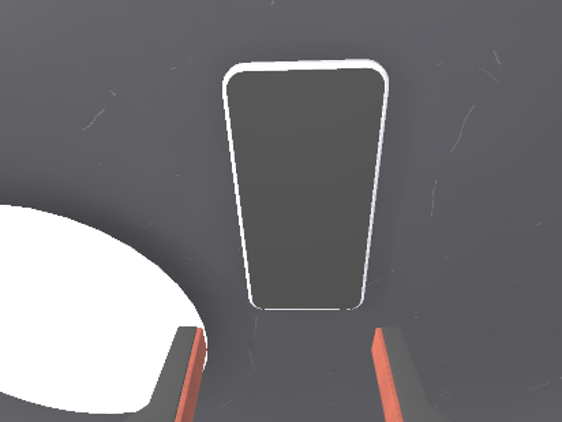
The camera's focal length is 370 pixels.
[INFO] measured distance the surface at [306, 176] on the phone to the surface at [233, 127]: 4.1 cm
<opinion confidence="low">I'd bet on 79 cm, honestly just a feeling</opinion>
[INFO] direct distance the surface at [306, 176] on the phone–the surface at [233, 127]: 4.1 cm
